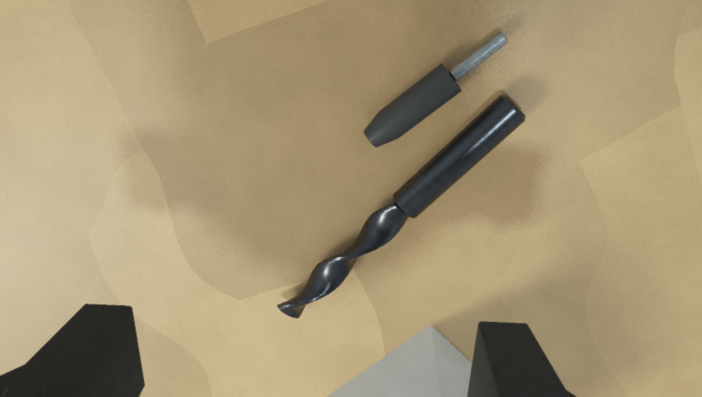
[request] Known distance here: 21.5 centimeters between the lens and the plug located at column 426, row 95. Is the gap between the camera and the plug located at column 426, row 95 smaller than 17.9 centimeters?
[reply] No.
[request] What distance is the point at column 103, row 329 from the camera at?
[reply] 13.6 centimeters.
